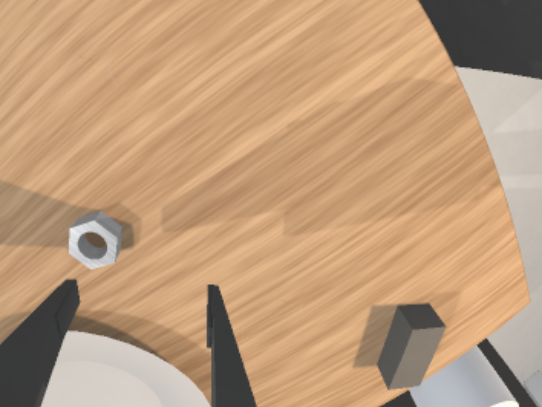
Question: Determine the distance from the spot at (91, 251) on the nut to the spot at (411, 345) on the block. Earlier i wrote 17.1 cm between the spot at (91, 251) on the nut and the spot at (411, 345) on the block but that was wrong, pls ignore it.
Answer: roughly 19.6 cm

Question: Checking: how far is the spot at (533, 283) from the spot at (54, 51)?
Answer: roughly 179.8 cm

